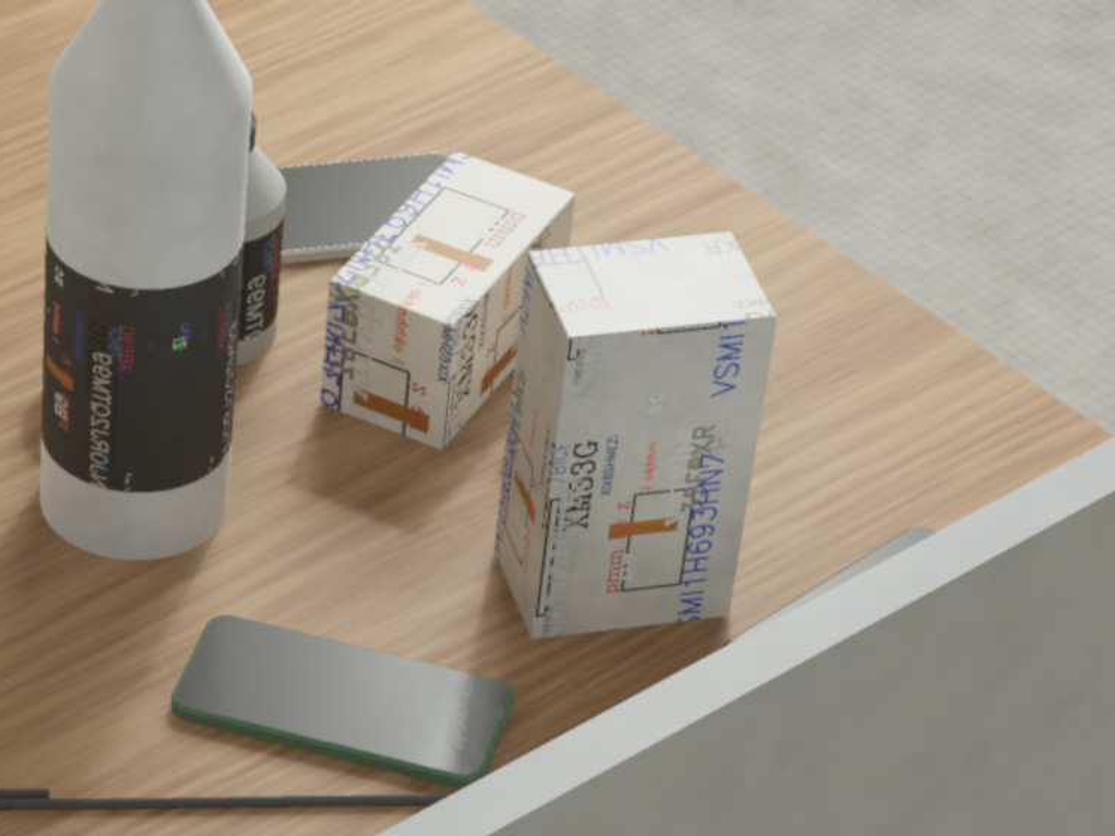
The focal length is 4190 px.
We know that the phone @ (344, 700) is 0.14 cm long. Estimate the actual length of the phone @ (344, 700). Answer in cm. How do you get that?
0.14 cm can't be right, so I'll go by the picture.
Distance from the camera: about 184.9 cm
Edges: (189, 662), (499, 739)
Span in pixels = sqrt((499 - 189)^2 + (739 - 662)^2) = 319 px
Physical span = distance from the camera * span in pixels / focal length = 184.9 * 319 / 4190 = 14.1 cm
